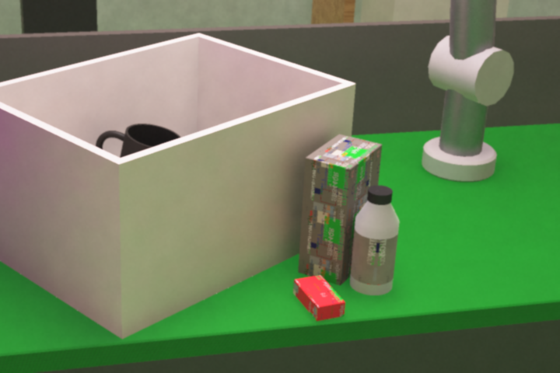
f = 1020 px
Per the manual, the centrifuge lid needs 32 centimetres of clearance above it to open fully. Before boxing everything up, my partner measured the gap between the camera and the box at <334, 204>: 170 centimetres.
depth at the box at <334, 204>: 170 centimetres
